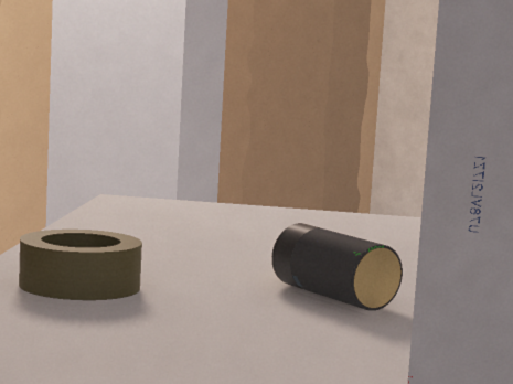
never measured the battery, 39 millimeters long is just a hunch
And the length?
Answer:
55 millimeters
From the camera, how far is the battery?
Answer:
557 millimeters
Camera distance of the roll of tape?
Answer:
556 millimeters
